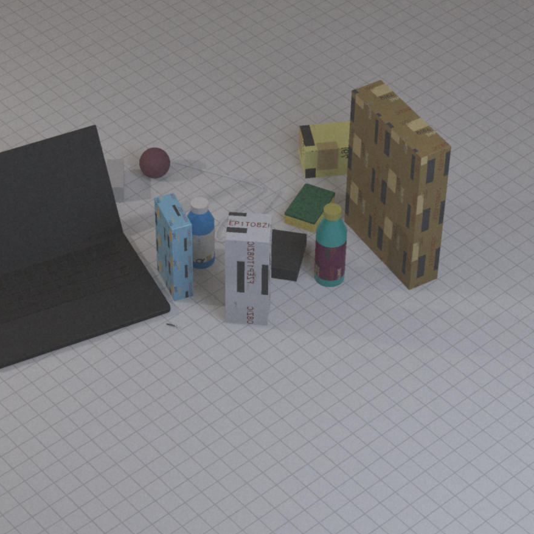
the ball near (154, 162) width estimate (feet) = 0.2
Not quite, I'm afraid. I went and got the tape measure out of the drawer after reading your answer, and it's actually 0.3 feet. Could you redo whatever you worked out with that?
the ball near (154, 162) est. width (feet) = 0.3
